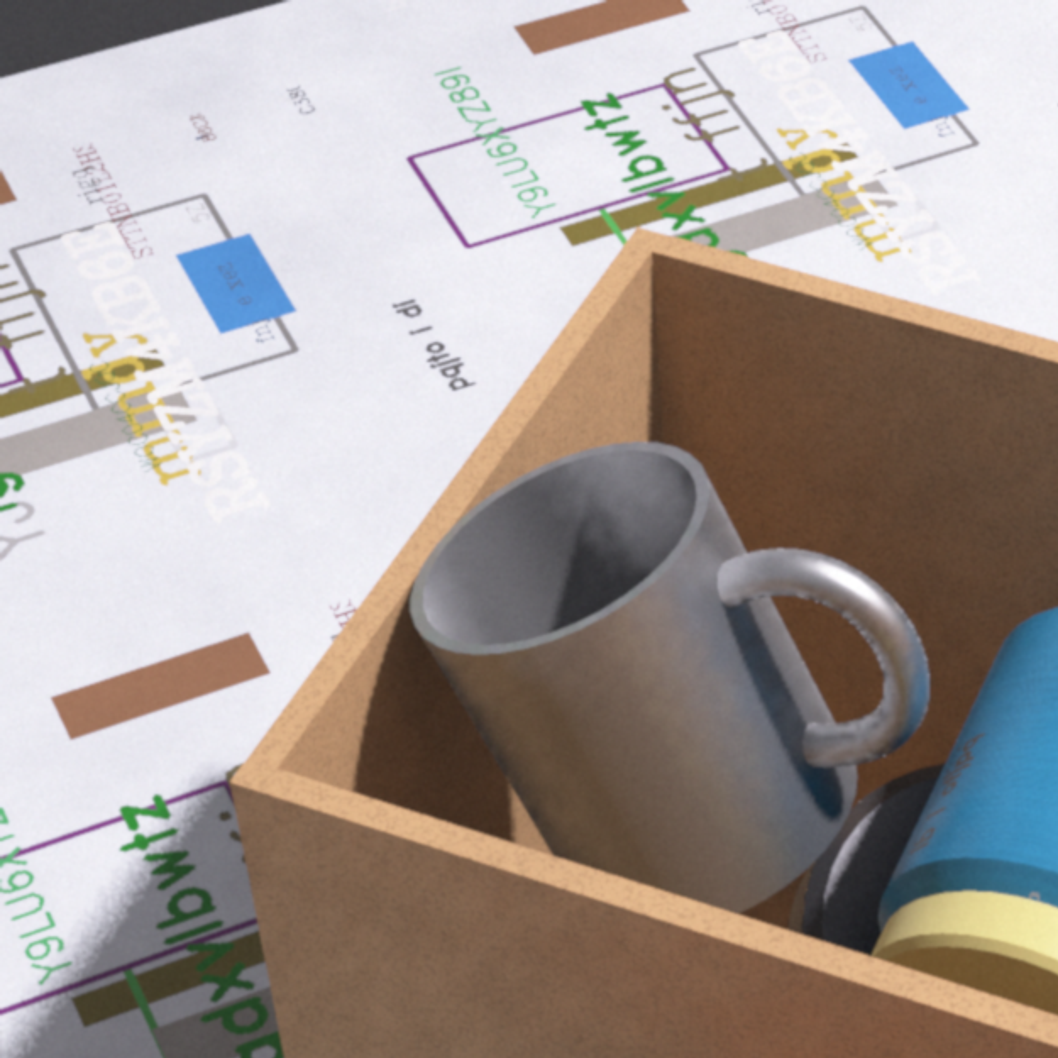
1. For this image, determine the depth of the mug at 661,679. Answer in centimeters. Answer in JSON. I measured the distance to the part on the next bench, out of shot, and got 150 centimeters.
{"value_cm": 76.7}
